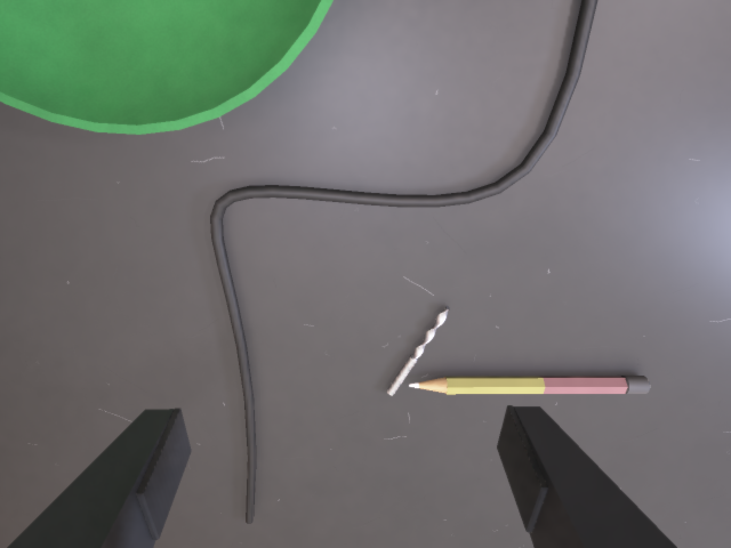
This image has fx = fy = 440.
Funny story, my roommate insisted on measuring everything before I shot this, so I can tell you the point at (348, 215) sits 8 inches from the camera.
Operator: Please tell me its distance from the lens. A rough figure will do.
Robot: 8 inches
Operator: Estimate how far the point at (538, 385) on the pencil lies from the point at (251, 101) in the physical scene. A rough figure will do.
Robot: 8 inches
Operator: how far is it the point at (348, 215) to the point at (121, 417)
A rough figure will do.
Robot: 7 inches
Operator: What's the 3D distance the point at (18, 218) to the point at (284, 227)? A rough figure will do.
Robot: 5 inches
